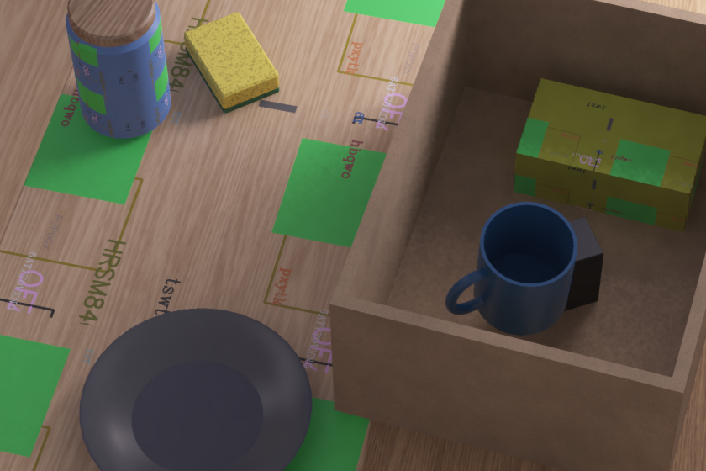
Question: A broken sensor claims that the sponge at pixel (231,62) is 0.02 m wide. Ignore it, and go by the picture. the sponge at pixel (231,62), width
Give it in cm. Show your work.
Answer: Distance from the camera ≈ 226.3 cm
Edges: (203, 79), (259, 45)
Apparent size = √((259 − 203)² + (79 − 45)²) = 66 px
Focal length ≈ 2300 px
Actual size = distance from the camera × apparent size ÷ focal length = 226.3 × 66 ÷ 2300 = 6.5 cm
